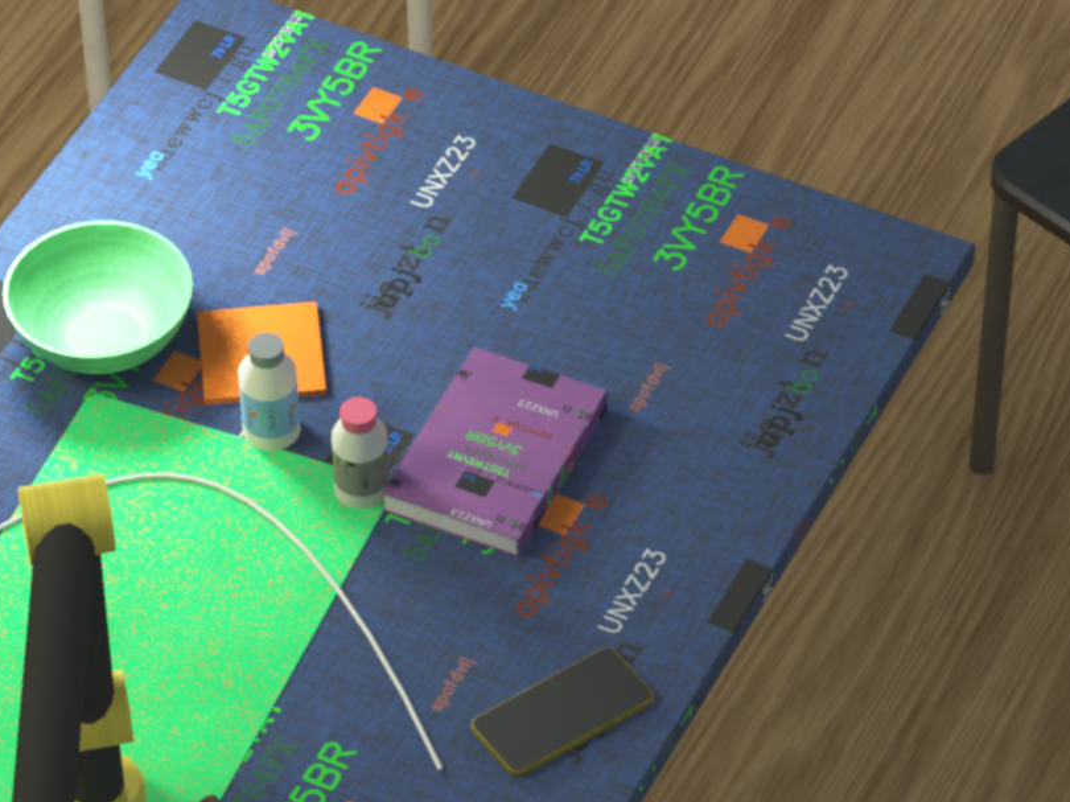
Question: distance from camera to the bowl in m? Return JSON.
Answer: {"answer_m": 4.26}

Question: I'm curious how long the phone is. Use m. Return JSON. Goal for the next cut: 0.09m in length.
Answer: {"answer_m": 0.14}

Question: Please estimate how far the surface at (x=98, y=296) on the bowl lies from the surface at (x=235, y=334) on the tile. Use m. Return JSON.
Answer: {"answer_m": 0.13}

